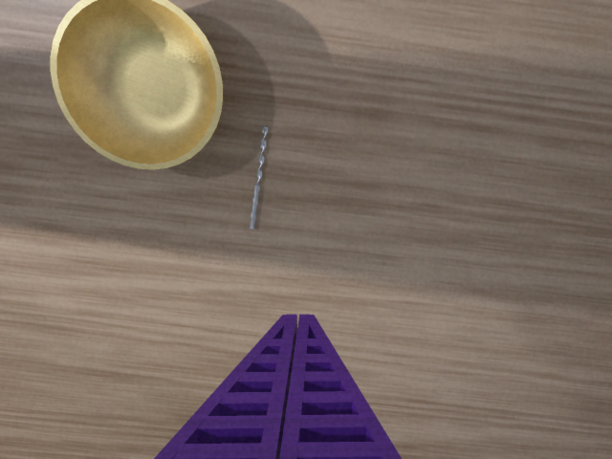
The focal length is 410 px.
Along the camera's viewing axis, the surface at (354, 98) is 0.22 meters out.
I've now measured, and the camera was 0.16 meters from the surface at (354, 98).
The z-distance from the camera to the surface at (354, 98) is 0.16 meters.
